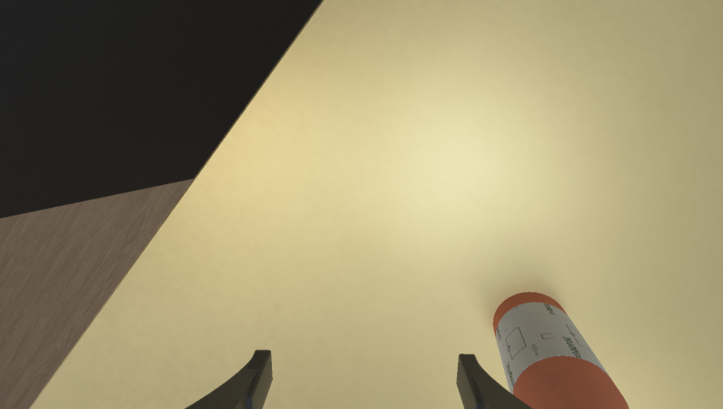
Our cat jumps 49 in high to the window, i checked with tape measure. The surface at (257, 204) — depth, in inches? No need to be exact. 11
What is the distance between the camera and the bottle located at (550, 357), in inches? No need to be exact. 7
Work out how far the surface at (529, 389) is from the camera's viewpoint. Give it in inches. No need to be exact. 7
